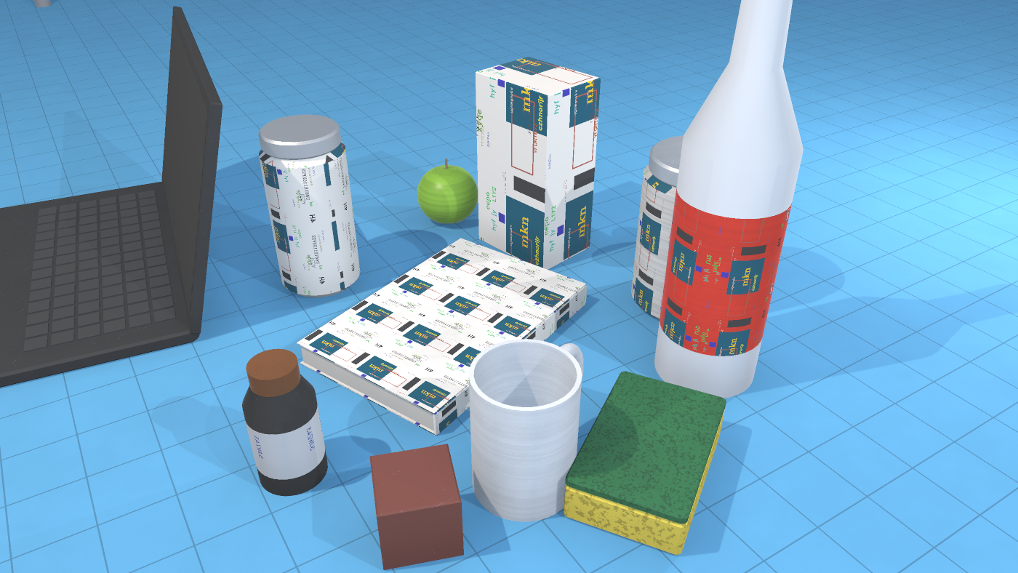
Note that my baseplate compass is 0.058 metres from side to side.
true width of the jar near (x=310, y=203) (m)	0.07
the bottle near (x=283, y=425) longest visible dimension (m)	0.1
